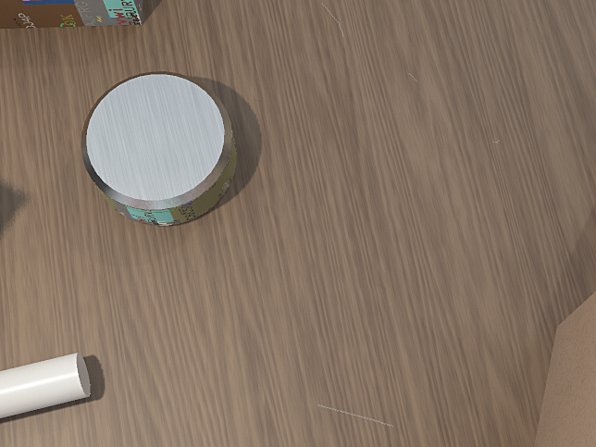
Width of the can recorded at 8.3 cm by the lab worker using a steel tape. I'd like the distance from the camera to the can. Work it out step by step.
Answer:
Real size ≈ 8.3 cm (as stated)
Edges: (88, 172), (230, 125)
Apparent size = √((230 − 88)² + (172 − 125)²) = 150 px
Focal length ≈ 910 px
Depth = focal length × real size ÷ apparent size = 910 × 8.3 ÷ 150 = 50.4 cm
